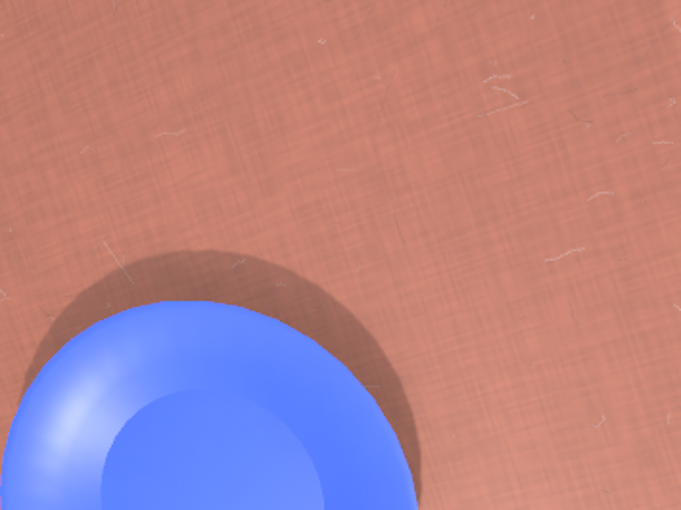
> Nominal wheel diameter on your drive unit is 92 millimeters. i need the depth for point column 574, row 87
268 millimeters
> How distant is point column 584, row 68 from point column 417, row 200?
65 millimeters
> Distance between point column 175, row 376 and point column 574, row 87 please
167 millimeters
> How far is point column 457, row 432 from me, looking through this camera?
276 millimeters
